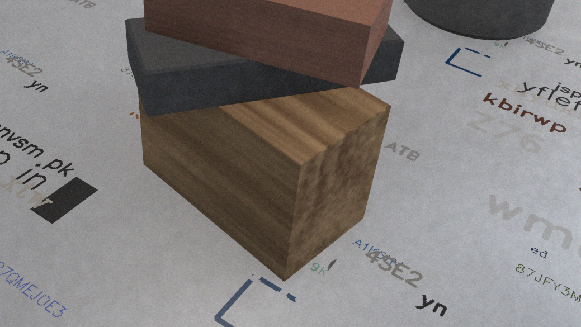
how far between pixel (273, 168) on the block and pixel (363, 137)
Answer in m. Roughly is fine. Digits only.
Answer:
0.03
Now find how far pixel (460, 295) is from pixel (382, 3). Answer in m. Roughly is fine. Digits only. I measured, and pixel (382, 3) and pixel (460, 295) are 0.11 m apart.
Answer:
0.11
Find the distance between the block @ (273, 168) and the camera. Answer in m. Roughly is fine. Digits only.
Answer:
0.2
